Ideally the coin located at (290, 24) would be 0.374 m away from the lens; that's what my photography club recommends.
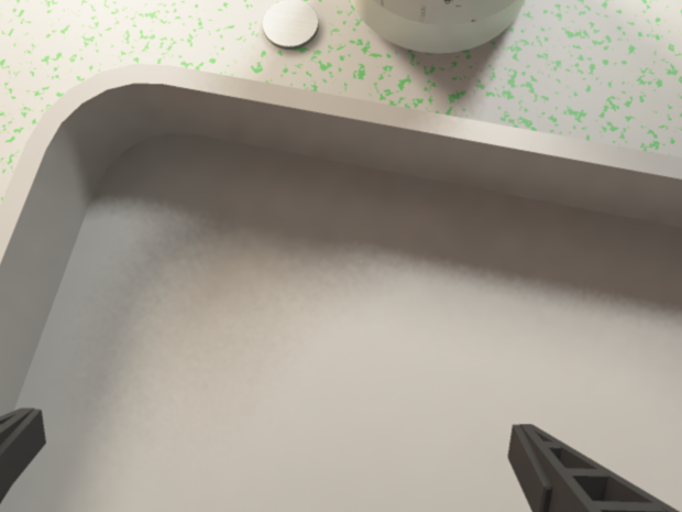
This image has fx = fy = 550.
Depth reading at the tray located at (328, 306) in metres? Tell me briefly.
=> Looks like 0.171 m.
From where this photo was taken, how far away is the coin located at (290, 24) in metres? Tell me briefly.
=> 0.201 m.
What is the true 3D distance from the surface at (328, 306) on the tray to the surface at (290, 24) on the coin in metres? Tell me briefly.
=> It comes to 0.105 m.
